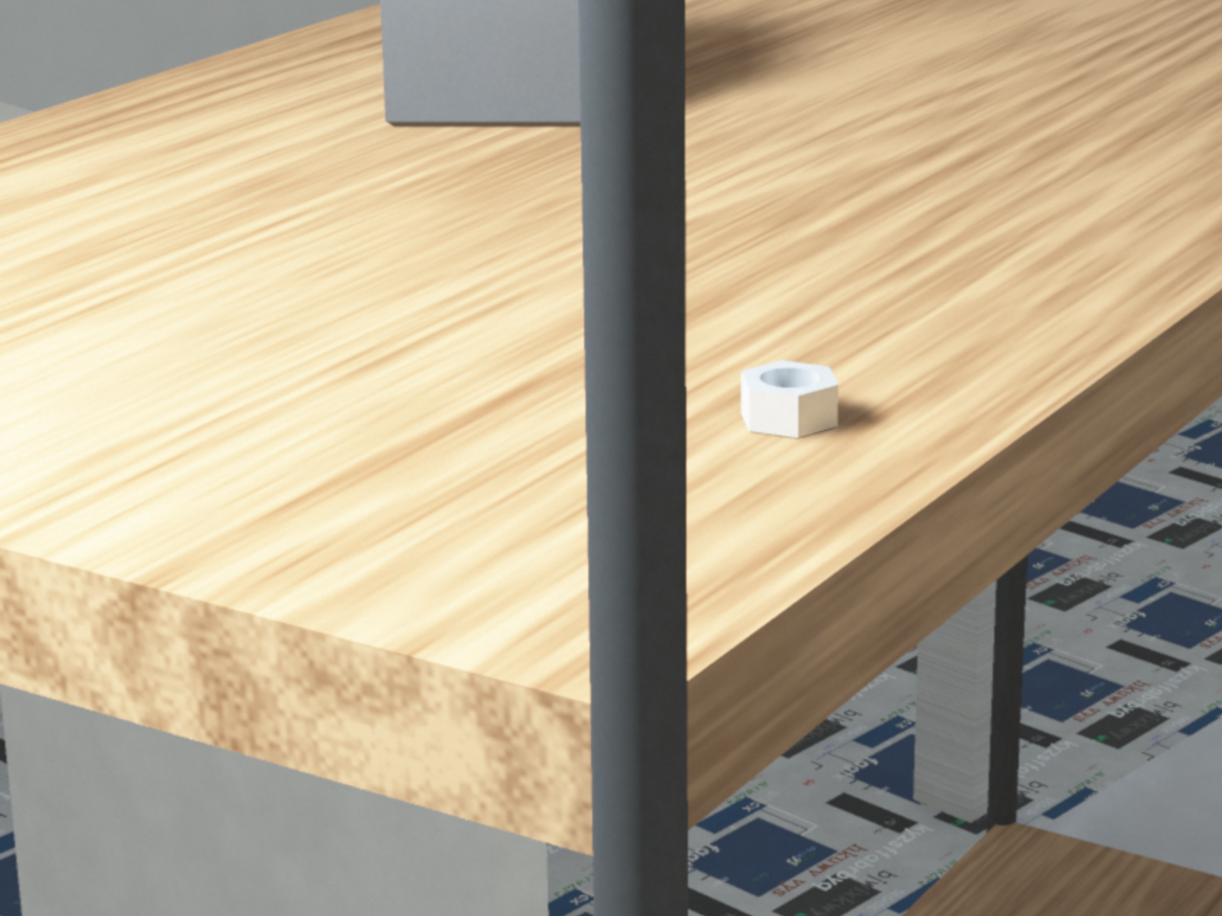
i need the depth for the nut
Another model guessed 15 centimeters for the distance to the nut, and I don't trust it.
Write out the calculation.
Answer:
Real size ≈ 1.0 cm
Edge pixels: (741, 399), (837, 399)
Apparent size = 837 − 741 = 96 px
Focal length ≈ 2950 px
Distance = focal length × real size ÷ apparent size = 2950 × 1.0 ÷ 96 = 30.7 cm
